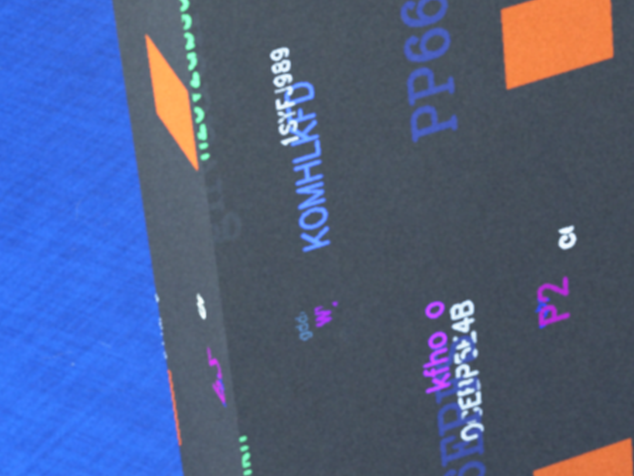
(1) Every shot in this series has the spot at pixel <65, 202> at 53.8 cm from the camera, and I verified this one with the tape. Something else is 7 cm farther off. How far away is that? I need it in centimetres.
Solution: 60.8 cm
